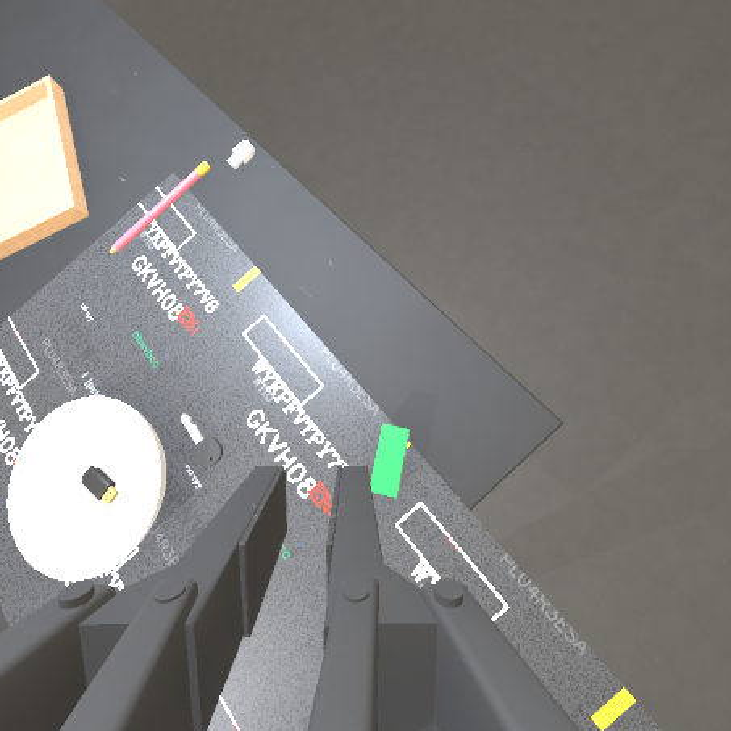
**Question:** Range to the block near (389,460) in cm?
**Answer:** 25.8cm

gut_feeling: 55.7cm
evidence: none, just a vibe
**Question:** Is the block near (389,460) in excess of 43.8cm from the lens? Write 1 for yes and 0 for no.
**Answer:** 0

